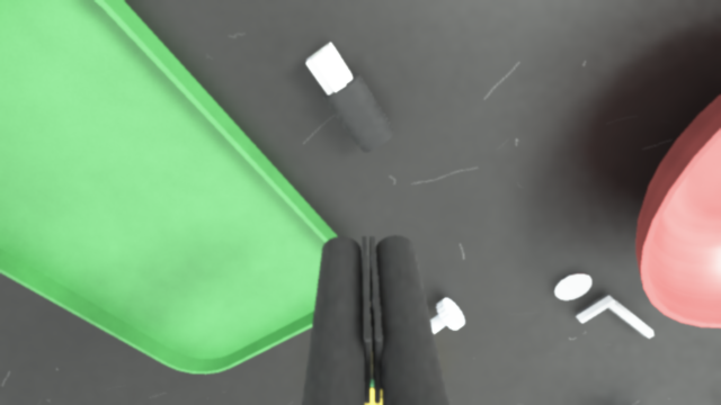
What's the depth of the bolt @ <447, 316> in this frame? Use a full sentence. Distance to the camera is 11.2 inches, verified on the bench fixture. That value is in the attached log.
In camera coordinates, the bolt @ <447, 316> has a depth of 11.2 inches.
